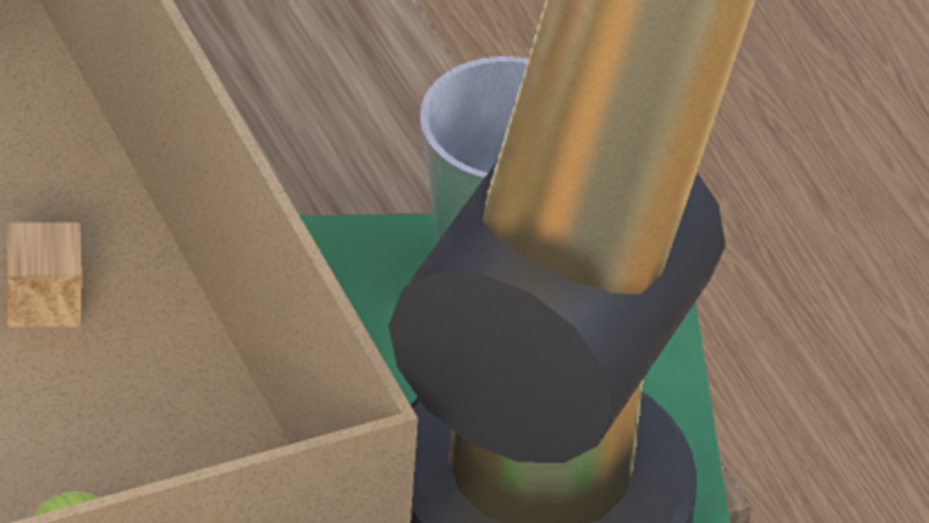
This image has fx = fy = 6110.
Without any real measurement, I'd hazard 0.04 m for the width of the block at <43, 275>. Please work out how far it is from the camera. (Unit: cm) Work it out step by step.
Real span ≈ 2.9 cm
Edge pixels: (7, 274), (80, 274)
Span in pixels = 80 - 7 = 73 px
Depth = focal length · real span / span in pixels = 6110 · 2.9 / 73 = 242.7 cm
